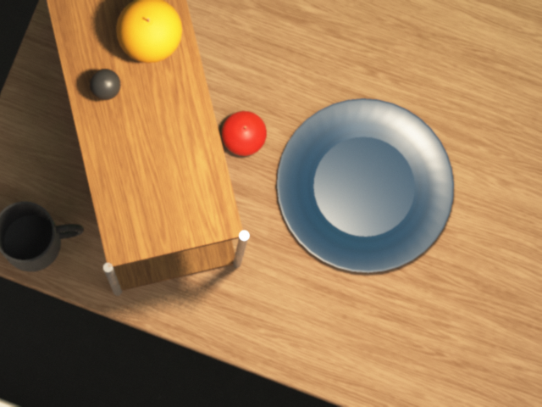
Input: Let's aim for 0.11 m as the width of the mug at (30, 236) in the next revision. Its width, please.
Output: 0.1 m
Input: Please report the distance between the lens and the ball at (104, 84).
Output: Roughly 1.88 m.
